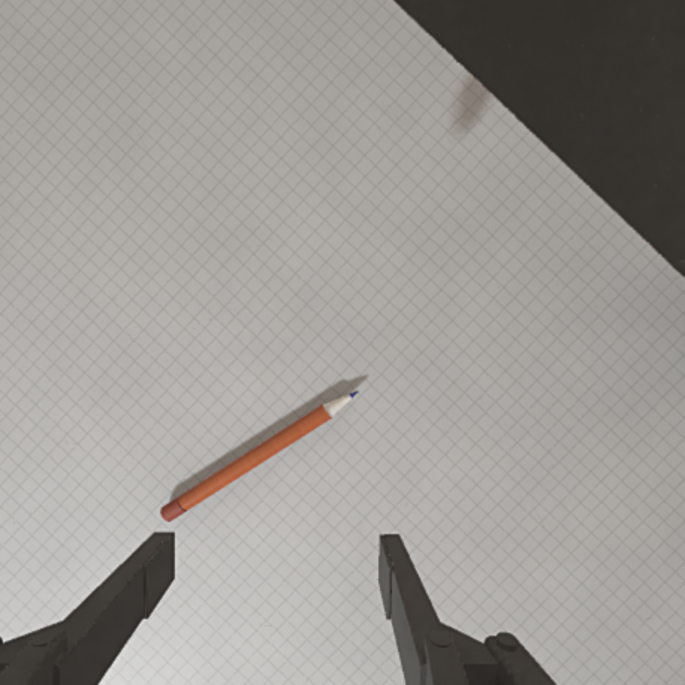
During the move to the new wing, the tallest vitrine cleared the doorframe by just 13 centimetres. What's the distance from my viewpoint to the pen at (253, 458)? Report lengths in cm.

24.5 centimeters

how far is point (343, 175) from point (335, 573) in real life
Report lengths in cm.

24.6 centimeters

